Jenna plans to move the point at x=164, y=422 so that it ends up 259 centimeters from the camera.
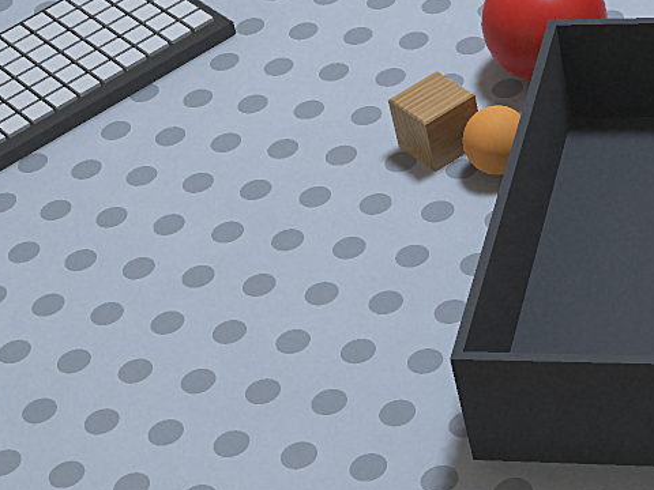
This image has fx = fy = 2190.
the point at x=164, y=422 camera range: 124 centimeters
